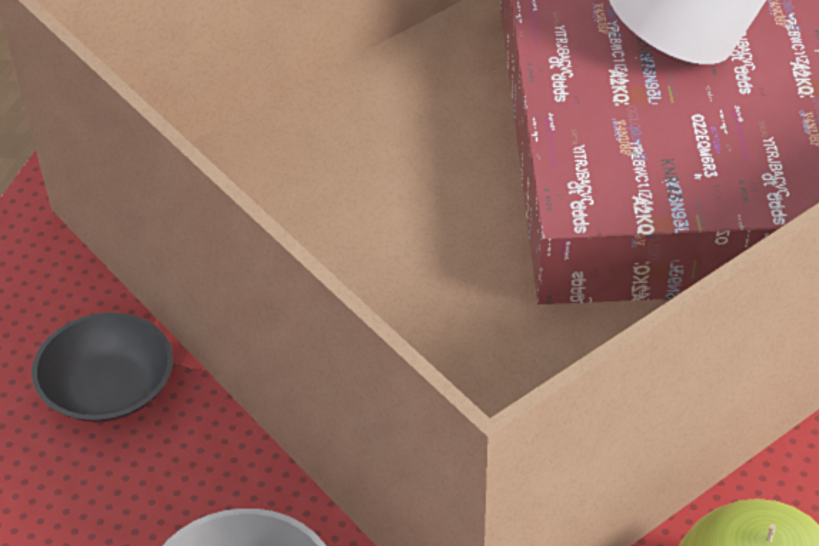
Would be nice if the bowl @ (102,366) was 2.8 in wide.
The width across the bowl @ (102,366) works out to 3 in.
